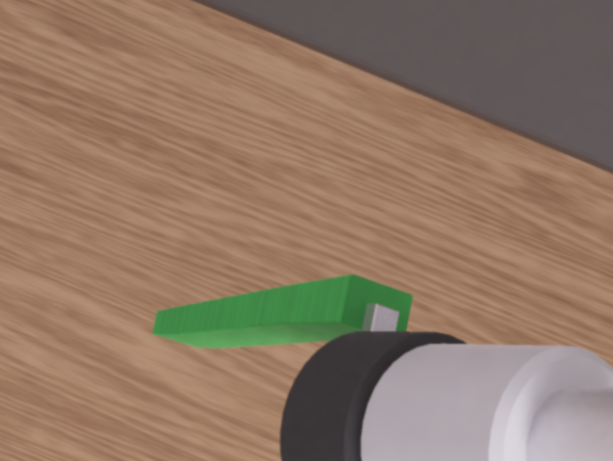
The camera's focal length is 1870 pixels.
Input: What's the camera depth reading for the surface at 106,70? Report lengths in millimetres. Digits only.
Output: 1764
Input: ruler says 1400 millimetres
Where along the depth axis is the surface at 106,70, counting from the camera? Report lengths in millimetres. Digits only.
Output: 1400
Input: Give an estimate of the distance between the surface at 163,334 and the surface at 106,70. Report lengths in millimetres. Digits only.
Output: 839
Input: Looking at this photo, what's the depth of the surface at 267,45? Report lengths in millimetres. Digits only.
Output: 1396
